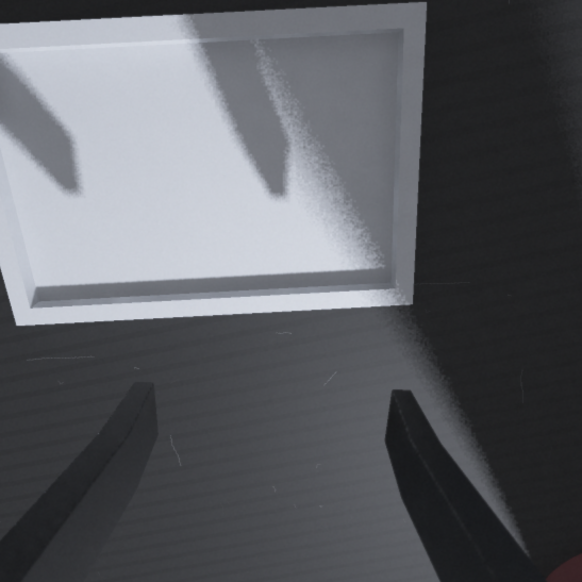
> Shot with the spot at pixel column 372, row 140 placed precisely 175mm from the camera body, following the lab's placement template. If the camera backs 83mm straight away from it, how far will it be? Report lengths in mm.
That would be 258mm.
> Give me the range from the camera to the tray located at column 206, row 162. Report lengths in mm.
176mm from the camera.
